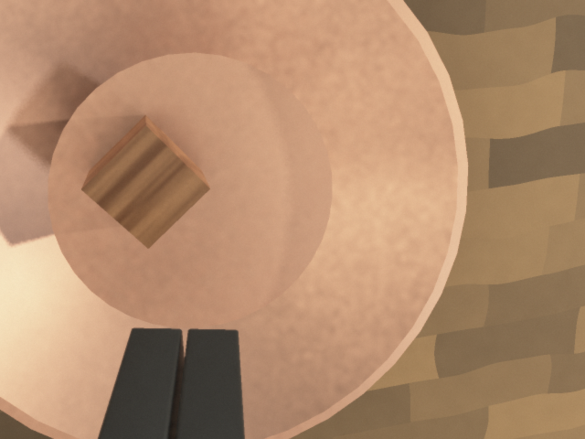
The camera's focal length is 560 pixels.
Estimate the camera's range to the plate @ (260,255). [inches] 6.7
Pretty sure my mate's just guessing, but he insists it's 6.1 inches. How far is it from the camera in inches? 6.7
